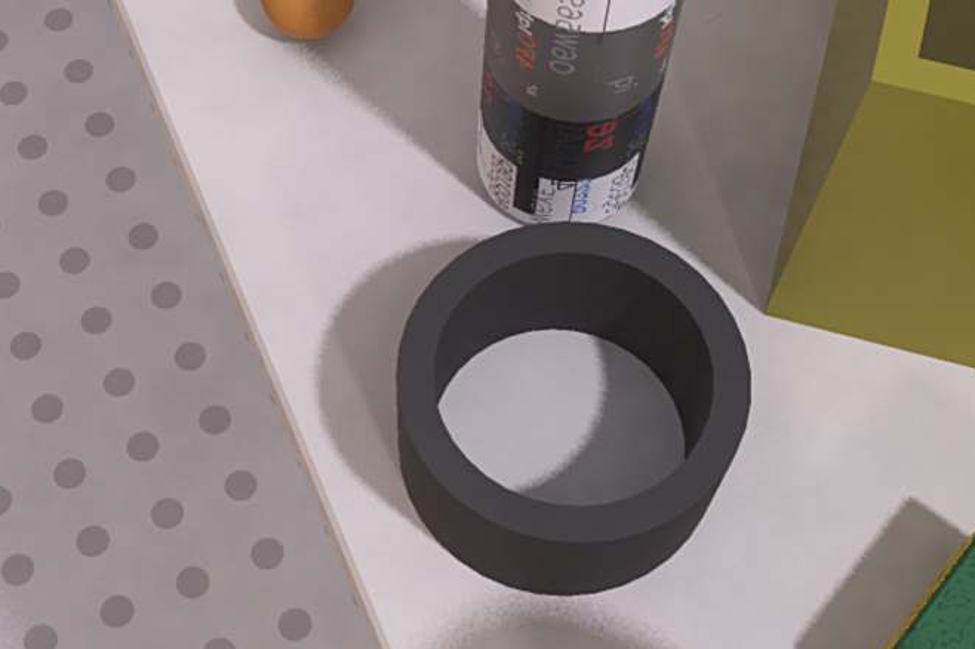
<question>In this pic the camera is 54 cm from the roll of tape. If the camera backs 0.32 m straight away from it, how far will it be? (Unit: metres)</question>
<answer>0.86 m.</answer>
